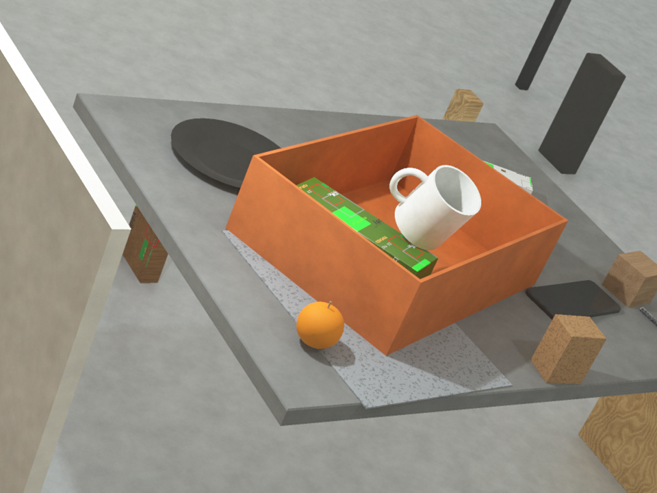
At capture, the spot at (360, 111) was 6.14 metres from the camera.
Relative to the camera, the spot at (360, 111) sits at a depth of 6.14 metres.
